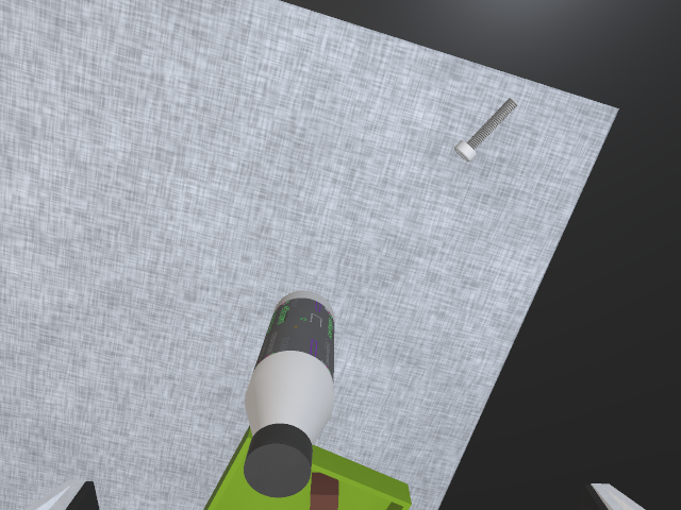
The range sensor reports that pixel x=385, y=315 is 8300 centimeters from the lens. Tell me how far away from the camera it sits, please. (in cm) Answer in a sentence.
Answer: Roughly 33.2 centimeters. The 8300 centimeters figure must have the wrong number or unit.
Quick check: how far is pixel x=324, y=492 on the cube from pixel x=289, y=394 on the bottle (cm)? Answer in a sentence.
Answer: They're about 19.6 centimeters apart.
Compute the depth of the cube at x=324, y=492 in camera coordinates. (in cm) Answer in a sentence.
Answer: I'd say 35.3 centimeters.
